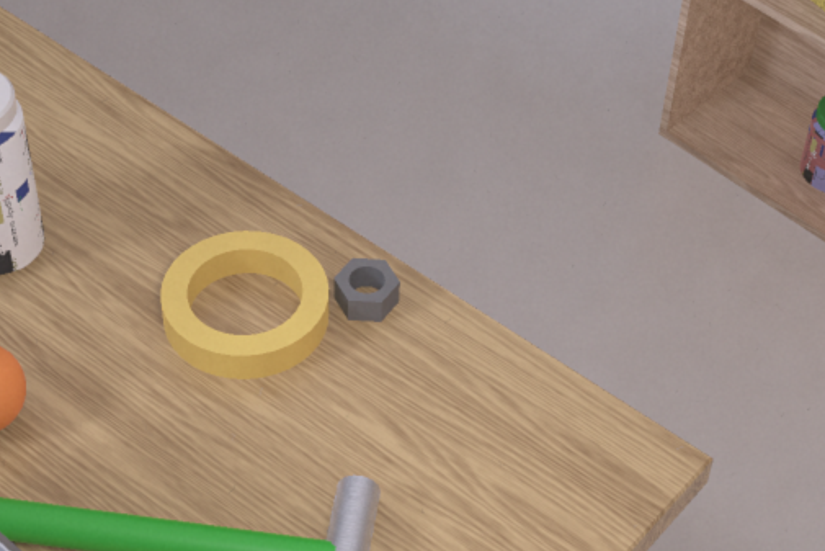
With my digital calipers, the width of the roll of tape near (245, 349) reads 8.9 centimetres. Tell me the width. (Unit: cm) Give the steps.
Physical size = 8.9 cm, as given
There's nothing to calculate: the width is 8.9 cm.
